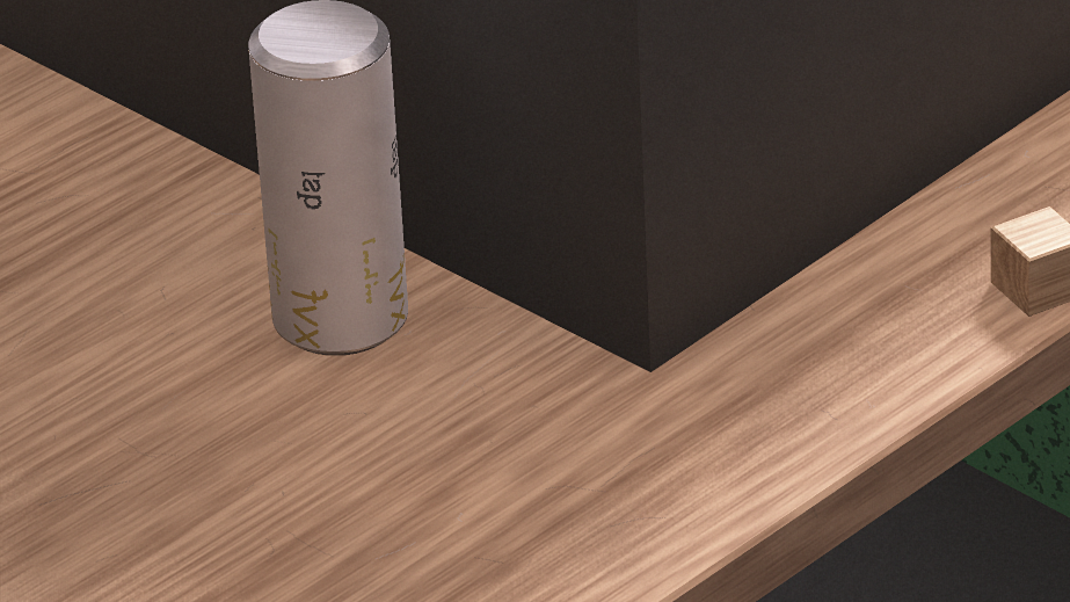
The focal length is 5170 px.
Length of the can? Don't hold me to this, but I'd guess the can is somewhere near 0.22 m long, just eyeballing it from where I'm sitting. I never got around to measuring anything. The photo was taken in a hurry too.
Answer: About 0.14 m.
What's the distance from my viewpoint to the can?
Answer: About 1.95 m.
